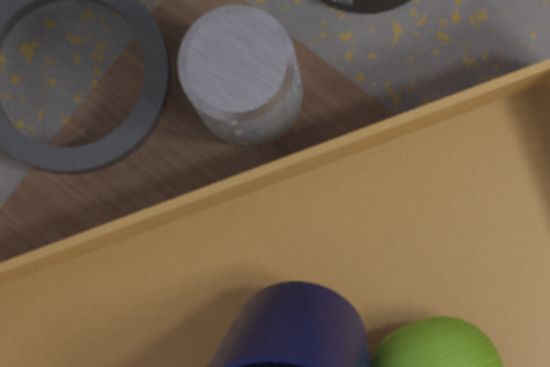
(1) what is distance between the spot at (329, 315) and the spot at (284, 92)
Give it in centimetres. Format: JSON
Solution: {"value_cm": 12}
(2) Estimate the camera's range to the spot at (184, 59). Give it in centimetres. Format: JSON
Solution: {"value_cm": 123}
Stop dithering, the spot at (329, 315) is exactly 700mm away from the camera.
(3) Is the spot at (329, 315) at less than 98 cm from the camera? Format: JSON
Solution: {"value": true}
